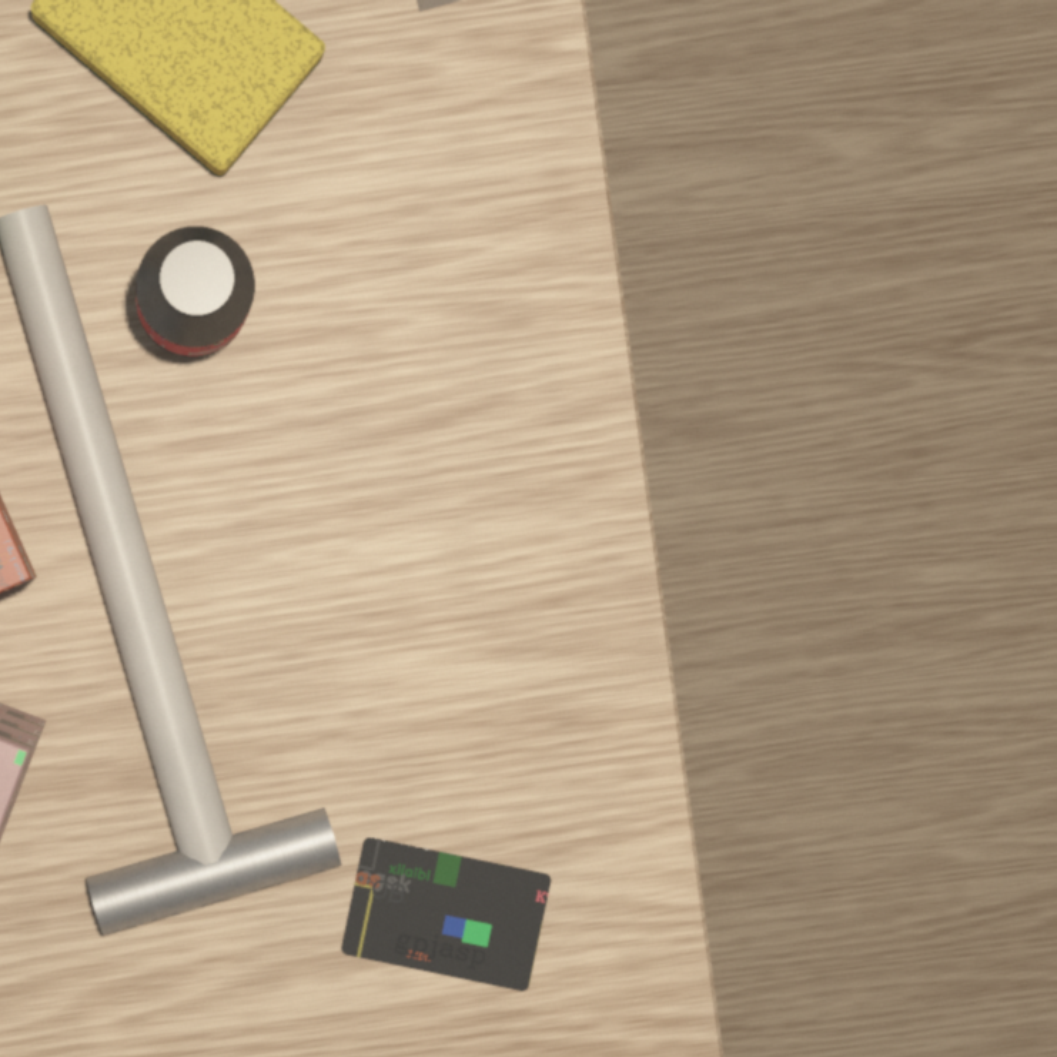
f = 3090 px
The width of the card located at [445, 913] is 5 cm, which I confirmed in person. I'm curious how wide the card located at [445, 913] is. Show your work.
Real size ~ 5.0 cm (from the question)
There's nothing to calculate: the width is 5.0 cm.
